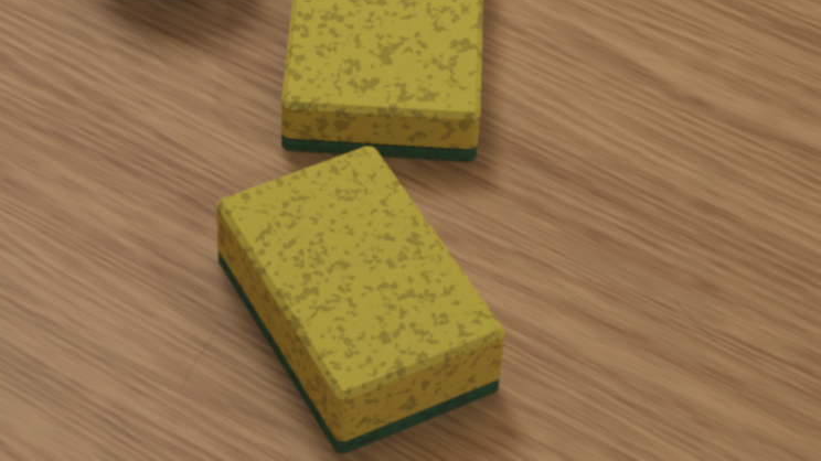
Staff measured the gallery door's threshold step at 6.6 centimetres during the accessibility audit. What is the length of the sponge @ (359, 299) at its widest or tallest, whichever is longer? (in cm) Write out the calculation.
Depth ≈ 78.7 cm
Opposite edges: (286, 175), (435, 416)
Span in the image = √((435 - 286)² + (416 - 175)²) = 283 px
Focal length ≈ 2330 px
Physical span = depth · span in the image / focal length = 78.7 · 283 / 2330 = 9.6 cm
